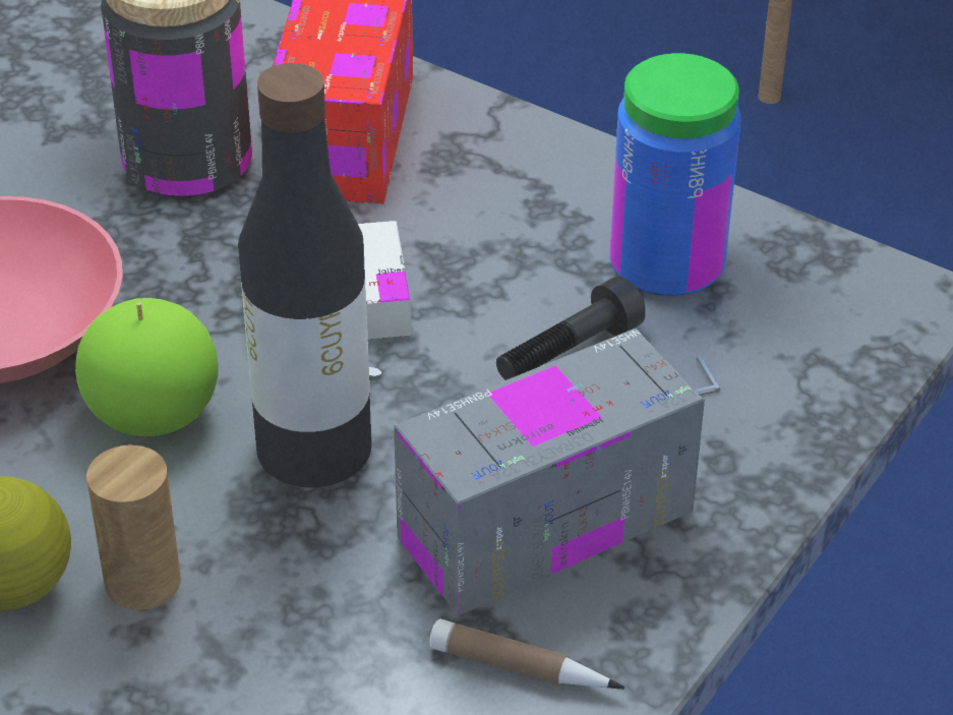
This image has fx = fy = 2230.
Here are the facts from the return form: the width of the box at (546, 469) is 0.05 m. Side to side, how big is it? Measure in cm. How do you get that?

Actual size = 5.0 cm (given)
Answer: 5.0 cm
